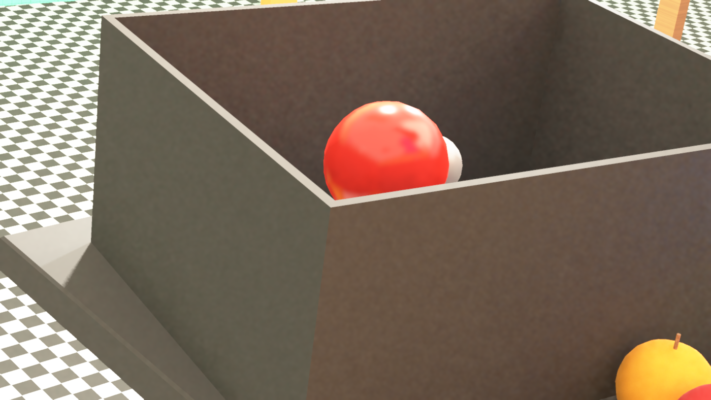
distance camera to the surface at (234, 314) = 31.9 inches
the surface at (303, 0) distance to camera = 168.7 inches
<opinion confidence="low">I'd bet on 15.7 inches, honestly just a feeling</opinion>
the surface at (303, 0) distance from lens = 168.7 inches
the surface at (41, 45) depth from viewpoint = 143.7 inches
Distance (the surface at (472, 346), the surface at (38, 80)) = 109.6 inches
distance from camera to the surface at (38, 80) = 134.9 inches
